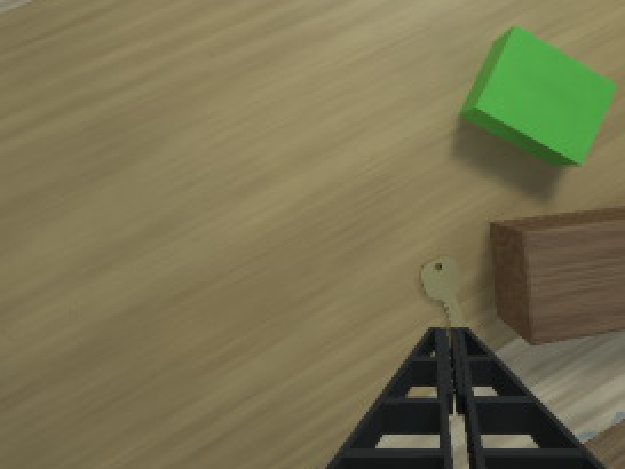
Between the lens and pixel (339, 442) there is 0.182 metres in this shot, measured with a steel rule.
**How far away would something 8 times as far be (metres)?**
That would be 1.456 metres.

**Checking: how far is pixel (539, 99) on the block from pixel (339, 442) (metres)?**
I get 0.152 metres.

